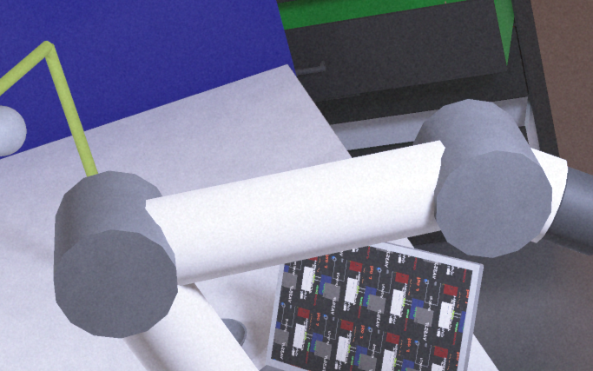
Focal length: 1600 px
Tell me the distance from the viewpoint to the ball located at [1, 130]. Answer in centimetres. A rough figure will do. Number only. 209
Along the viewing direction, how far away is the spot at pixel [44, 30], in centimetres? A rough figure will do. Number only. 289
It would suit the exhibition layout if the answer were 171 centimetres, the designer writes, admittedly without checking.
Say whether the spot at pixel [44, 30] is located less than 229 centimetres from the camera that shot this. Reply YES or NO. NO
